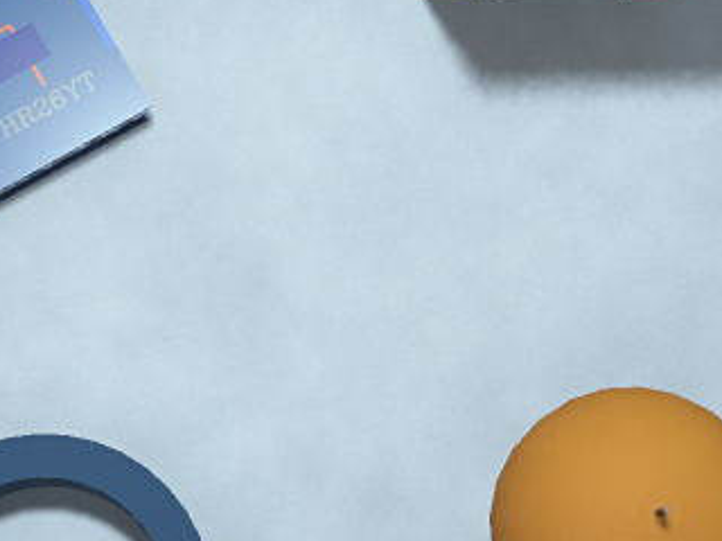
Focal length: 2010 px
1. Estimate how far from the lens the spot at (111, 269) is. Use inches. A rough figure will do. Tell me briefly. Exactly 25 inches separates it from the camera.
The spot at (111, 269) sits 25 inches from the camera.
